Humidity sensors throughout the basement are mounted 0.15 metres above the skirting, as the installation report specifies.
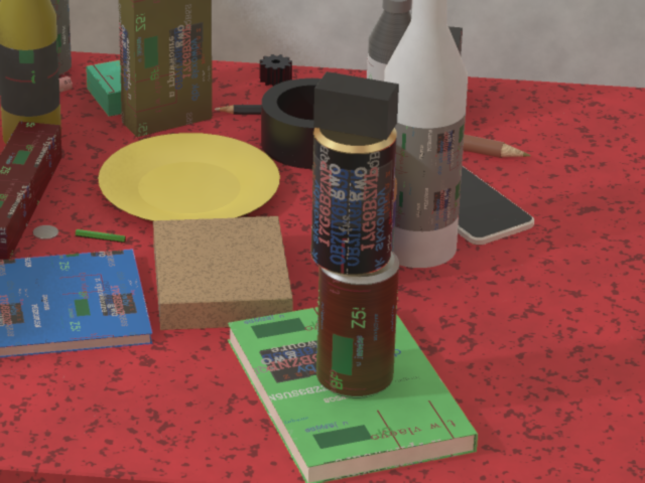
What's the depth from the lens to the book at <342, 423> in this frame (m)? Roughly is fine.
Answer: Roughly 1.8 metres
